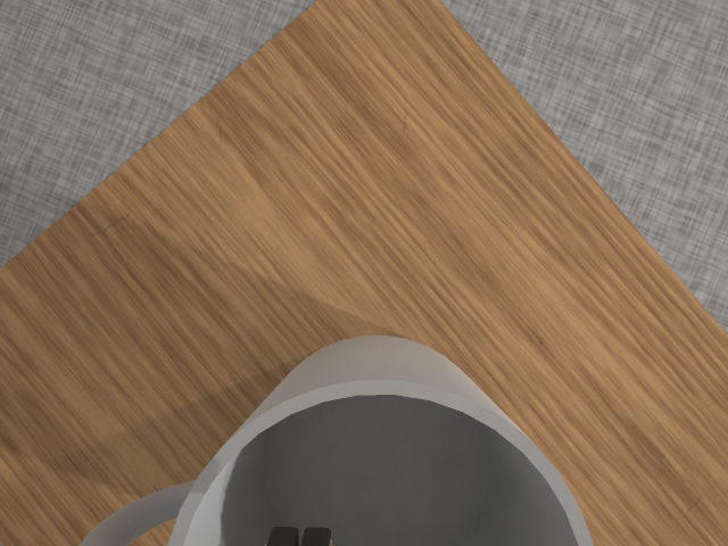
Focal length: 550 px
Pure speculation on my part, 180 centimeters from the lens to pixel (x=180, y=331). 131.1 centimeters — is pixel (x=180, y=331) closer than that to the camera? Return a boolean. true
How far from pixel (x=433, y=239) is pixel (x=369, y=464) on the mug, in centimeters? 8.6 centimeters
